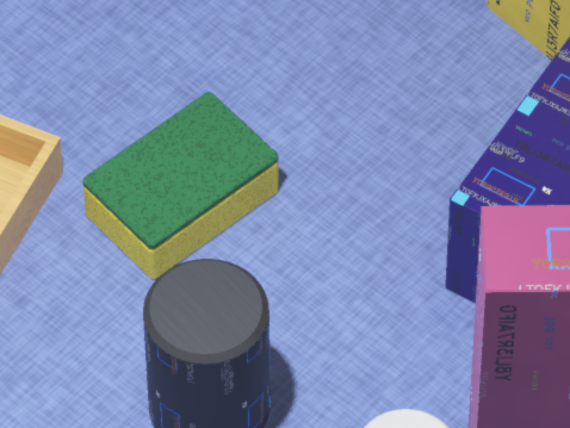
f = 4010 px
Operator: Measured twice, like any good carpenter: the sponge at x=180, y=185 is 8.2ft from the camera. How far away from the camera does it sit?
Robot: 8.2ft.
